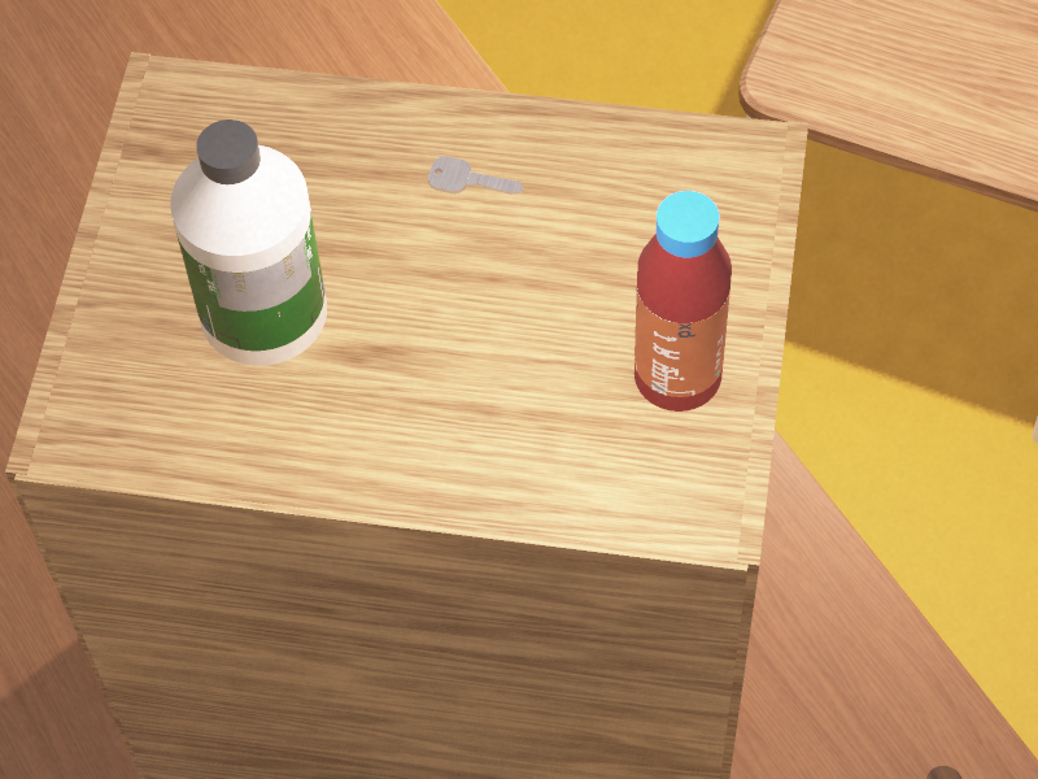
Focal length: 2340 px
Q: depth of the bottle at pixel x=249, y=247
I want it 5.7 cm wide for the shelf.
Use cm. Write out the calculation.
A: Actual size: about 6.7 cm
Edges: (182, 254), (313, 229)
Size in pixels = sqrt((313 - 182)^2 + (254 - 229)^2) = 133 px
Distance from the camera = focal length * actual size / size in pixels = 2340 * 6.7 / 133 = 117.9 cm
